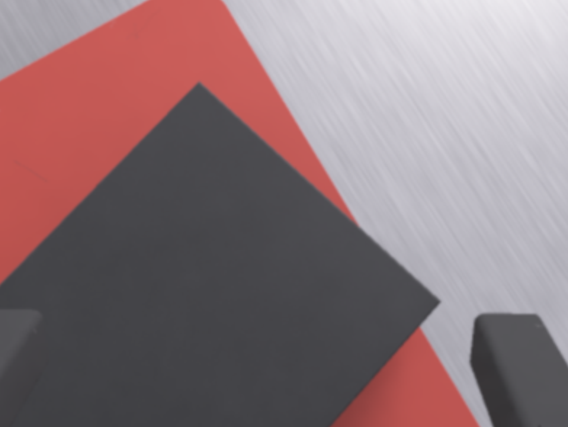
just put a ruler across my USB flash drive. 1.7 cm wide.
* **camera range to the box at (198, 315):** 21.6 cm
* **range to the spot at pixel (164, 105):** 27.1 cm
